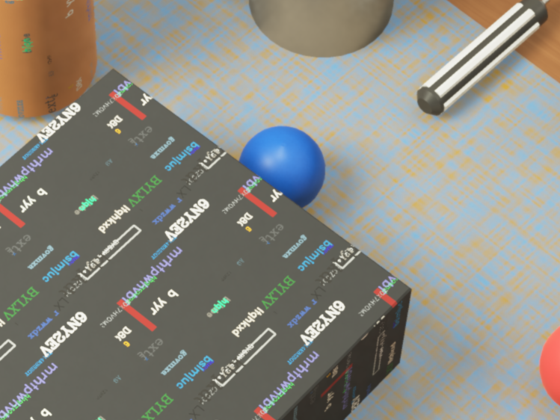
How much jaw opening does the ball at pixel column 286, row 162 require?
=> 0.035 metres
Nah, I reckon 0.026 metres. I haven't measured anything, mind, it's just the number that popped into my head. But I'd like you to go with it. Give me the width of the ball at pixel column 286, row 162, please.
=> 0.035 metres
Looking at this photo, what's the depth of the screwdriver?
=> 0.977 metres
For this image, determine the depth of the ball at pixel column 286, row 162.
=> 0.92 metres
